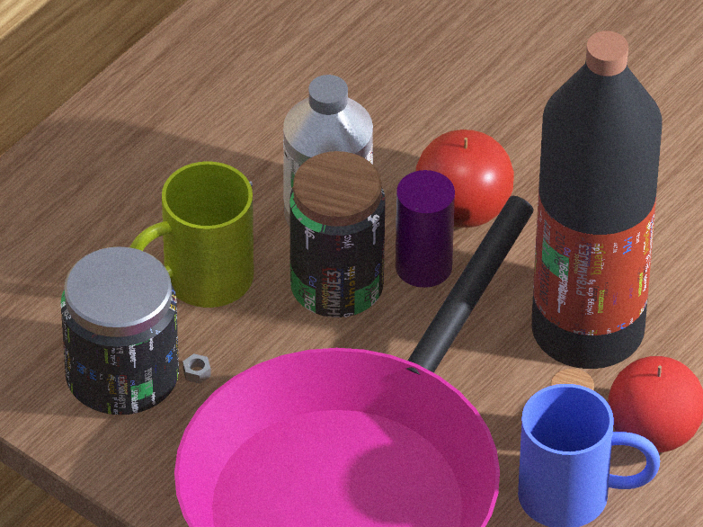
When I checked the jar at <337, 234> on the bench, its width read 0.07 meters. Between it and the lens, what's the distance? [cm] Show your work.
Real span = 7.0 cm, as given
Endpoints: (289, 234), (384, 234)
Span in pixels = 384 - 289 = 95 px
Focal length: about 4640 px
Depth = focal length * real span / span in pixels = 4640 * 7.0 / 95 = 341.9 cm
